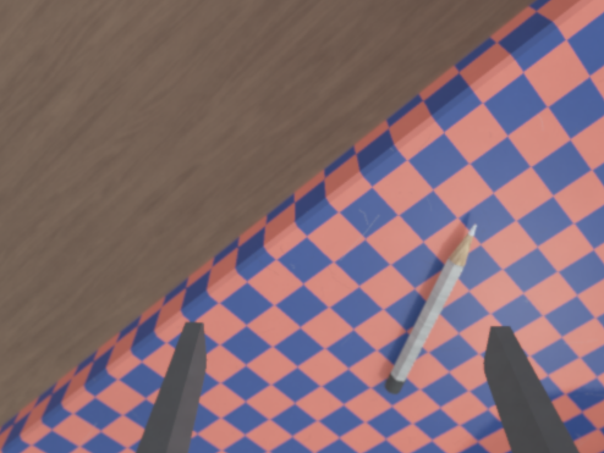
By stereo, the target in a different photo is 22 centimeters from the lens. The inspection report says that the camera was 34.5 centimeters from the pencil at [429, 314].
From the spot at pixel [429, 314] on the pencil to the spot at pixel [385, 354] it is 4.6 centimeters.
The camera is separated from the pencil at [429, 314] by 34.5 centimeters.
